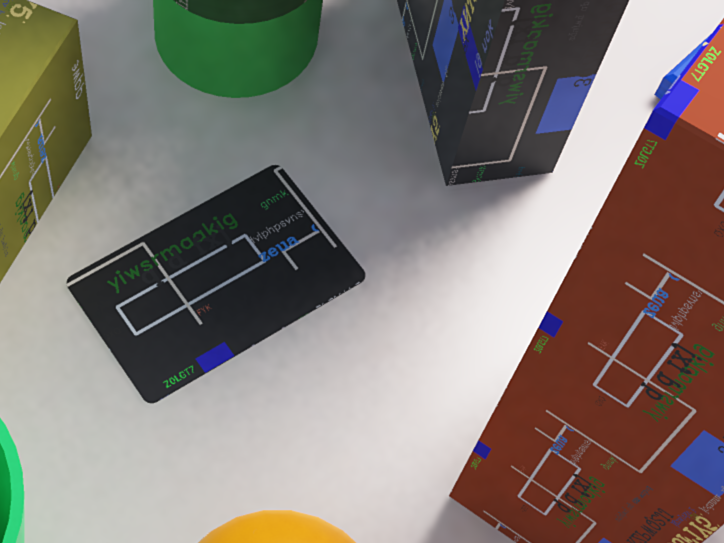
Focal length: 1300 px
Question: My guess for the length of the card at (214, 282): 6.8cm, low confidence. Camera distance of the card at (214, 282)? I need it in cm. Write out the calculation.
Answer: True span: about 8.6 cm
Opposite edges: (105, 343), (321, 217)
Apparent span = sqrt((321 - 105)^2 + (343 - 217)^2) = 250 px
Depth = focal length * true span / apparent span = 1300 * 8.6 / 250 = 44.7 cm
